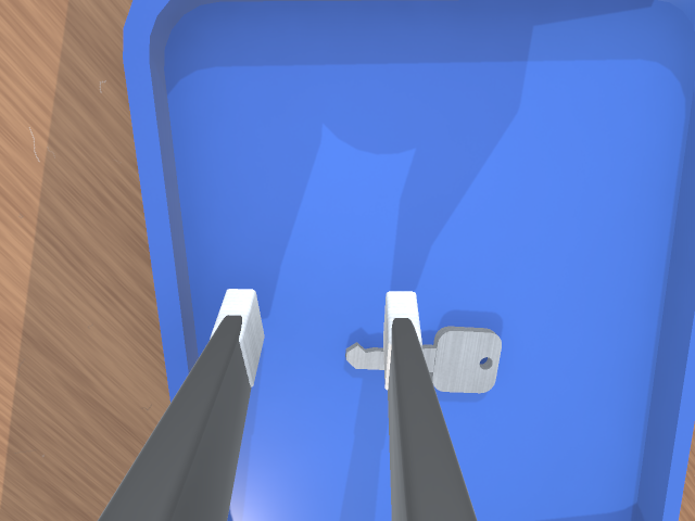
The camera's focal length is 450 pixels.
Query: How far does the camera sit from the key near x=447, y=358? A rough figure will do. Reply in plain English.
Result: 13 centimeters, roughly.
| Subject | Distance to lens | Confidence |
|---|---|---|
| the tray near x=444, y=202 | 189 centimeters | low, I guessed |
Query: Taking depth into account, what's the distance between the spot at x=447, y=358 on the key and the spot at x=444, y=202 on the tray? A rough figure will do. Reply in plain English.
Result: Approximately 5 centimeters.
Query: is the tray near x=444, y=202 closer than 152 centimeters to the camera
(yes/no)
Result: Yes
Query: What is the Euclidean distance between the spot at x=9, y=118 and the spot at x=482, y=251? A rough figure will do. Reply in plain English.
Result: Around 13 centimeters.
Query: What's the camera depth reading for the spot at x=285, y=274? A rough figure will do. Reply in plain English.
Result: Looks like 12 centimeters.
